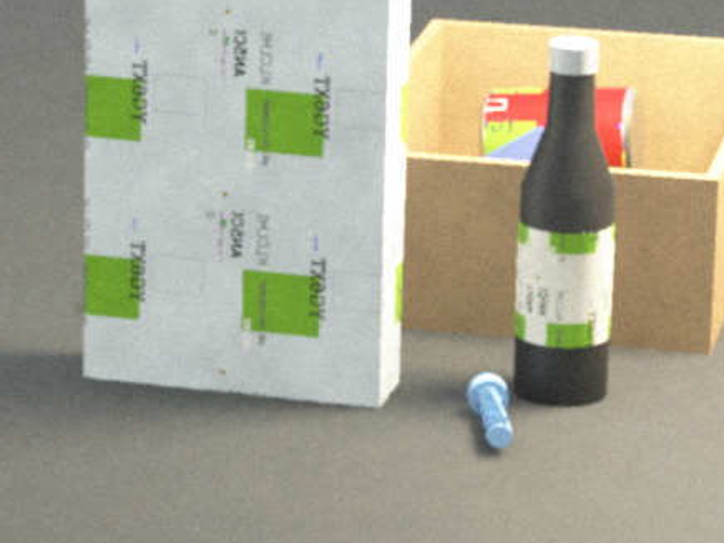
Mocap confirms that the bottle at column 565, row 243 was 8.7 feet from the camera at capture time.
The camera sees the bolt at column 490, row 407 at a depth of 8.6 feet.
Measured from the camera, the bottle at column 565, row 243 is 8.7 feet away.
